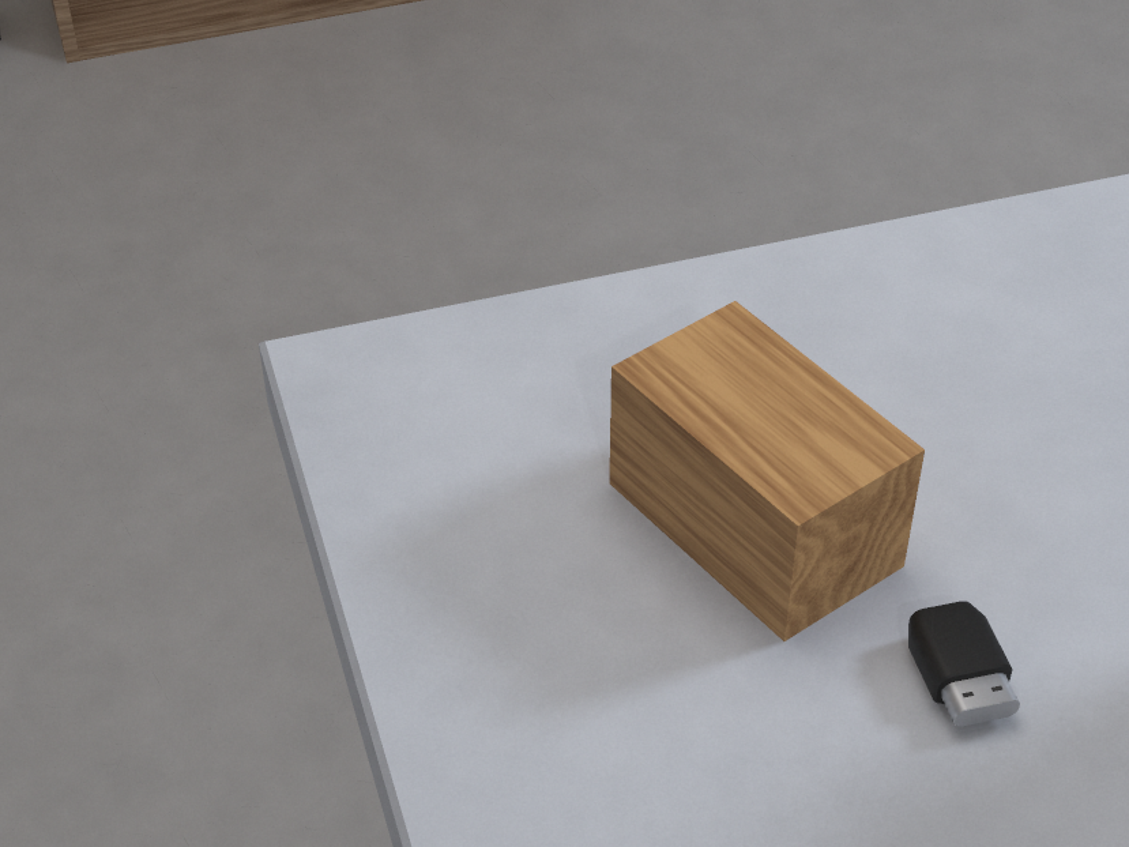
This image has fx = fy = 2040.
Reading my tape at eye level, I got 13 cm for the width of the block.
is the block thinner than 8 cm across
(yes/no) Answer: No
